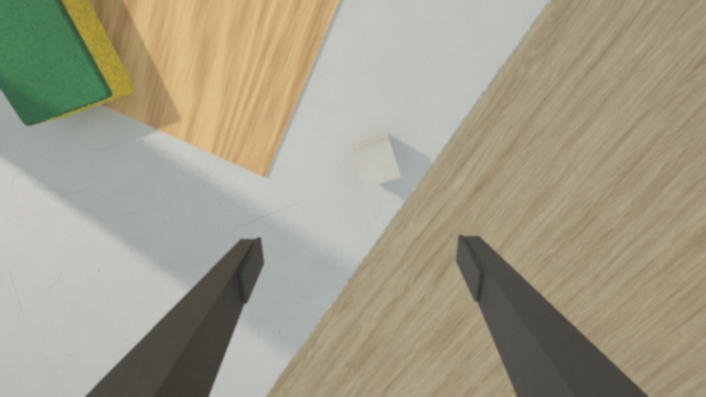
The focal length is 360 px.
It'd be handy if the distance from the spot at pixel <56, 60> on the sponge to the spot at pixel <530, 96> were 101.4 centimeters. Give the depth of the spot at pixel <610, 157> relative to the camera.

90.6 centimeters

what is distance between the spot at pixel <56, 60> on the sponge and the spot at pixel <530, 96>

88.1 centimeters

